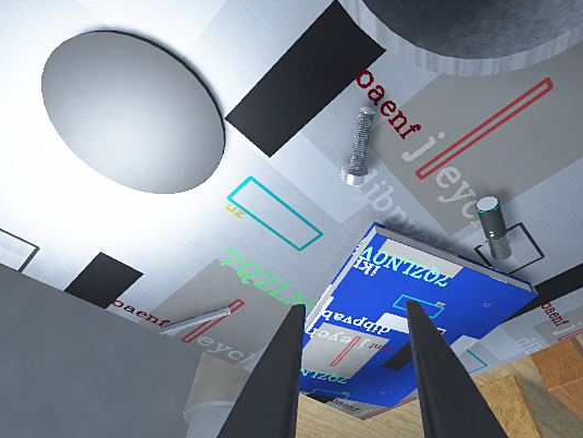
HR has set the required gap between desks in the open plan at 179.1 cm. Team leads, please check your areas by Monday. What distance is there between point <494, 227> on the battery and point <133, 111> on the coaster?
21.8 cm
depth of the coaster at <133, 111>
19.1 cm
